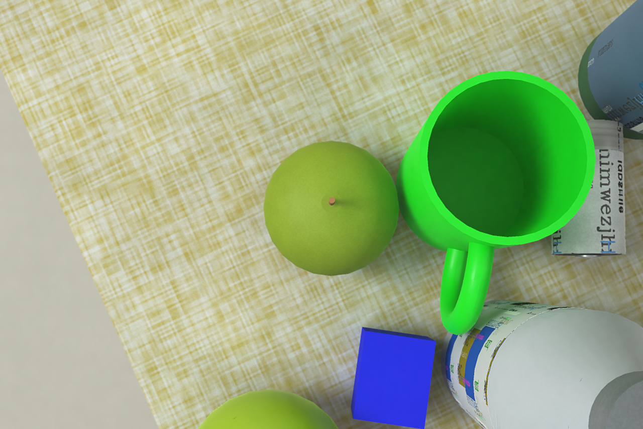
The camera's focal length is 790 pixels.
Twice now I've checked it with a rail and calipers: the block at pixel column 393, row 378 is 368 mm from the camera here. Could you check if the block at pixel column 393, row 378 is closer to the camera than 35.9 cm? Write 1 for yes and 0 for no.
0

